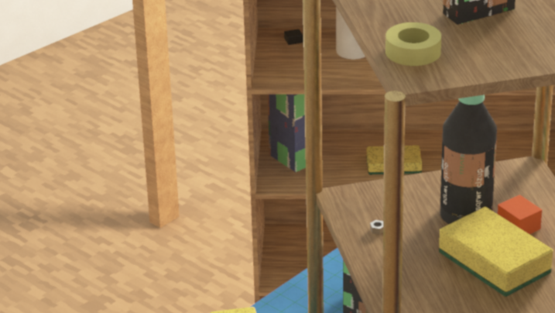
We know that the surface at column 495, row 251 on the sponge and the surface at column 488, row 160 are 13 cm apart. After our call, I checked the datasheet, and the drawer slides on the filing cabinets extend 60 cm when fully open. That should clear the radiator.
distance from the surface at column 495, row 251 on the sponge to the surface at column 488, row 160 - 13 cm
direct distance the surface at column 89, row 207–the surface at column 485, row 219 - 279 cm
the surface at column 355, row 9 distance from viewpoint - 208 cm
